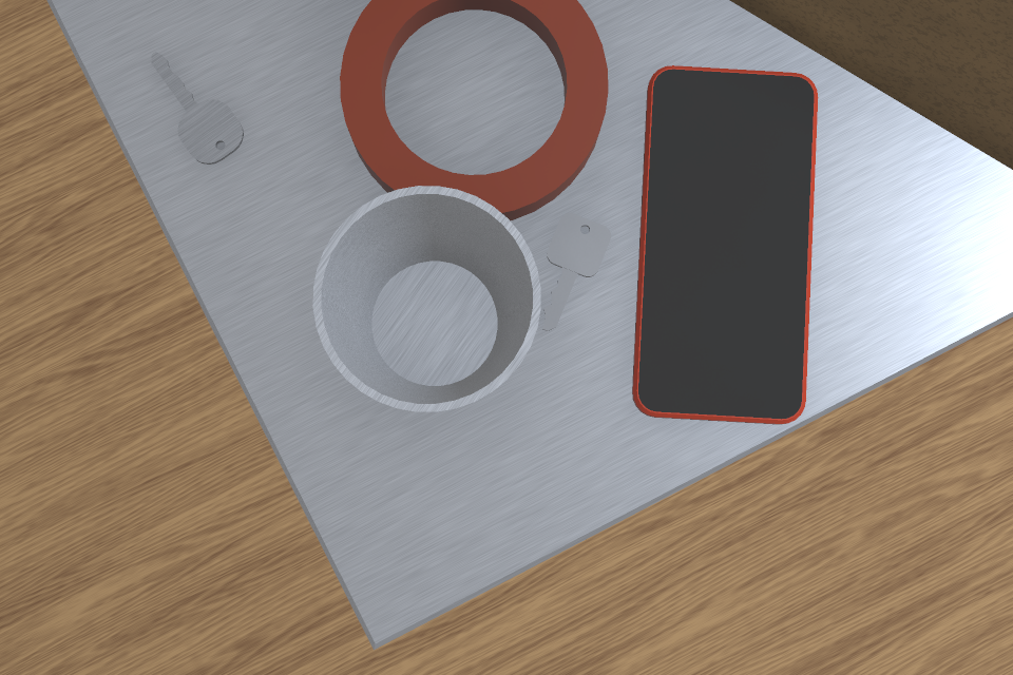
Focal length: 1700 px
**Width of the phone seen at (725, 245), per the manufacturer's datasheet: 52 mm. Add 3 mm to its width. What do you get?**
55 mm

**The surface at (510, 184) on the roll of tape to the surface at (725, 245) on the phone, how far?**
68 mm

